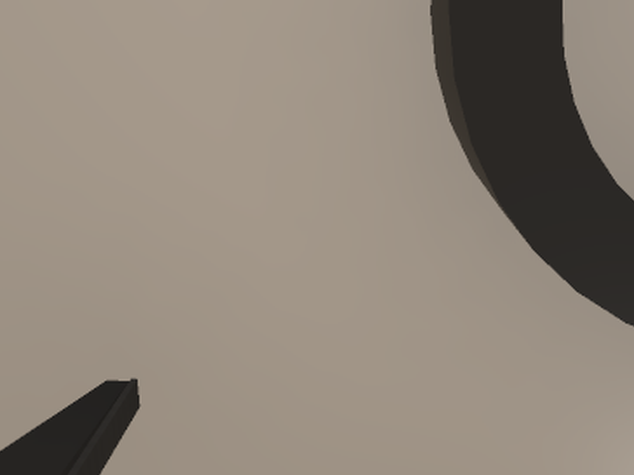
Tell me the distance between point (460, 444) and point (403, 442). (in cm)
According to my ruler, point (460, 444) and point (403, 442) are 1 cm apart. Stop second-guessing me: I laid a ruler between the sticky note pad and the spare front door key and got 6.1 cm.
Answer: 1 cm
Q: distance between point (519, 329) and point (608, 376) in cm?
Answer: 1.8 cm
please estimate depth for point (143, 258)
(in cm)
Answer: 11.4 cm
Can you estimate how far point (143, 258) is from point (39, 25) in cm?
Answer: 3.7 cm
